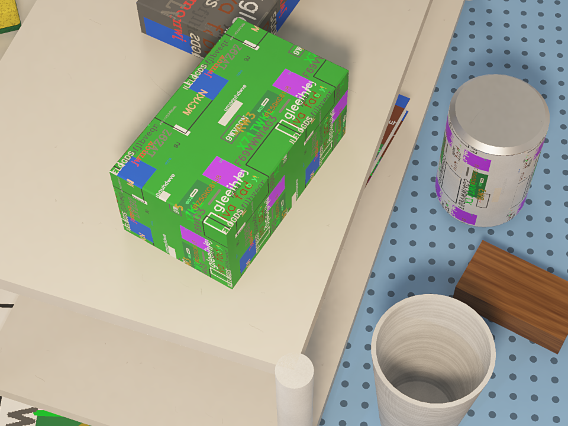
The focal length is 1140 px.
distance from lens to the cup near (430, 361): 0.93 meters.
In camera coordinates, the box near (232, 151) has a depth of 0.703 meters.
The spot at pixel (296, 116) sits 0.717 meters from the camera.
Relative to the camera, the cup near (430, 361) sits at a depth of 0.93 meters.
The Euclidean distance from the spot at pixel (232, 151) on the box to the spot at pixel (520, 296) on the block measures 0.374 meters.
